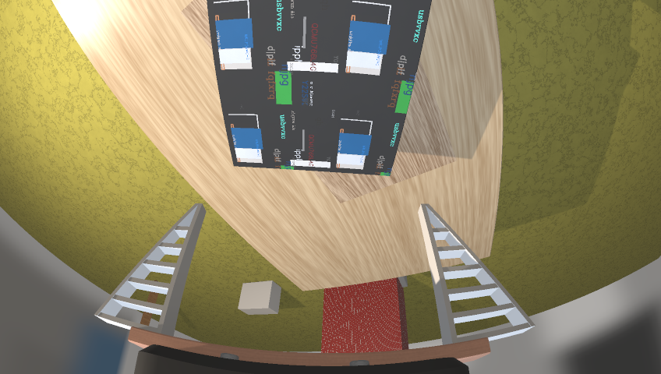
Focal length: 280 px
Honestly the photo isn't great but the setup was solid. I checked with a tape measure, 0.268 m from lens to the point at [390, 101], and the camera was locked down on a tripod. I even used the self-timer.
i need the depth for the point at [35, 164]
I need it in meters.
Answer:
1.266 m
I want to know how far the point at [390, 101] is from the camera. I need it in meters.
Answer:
0.268 m
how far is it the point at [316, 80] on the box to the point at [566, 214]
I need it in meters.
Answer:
2.054 m
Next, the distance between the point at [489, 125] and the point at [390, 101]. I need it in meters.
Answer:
0.202 m
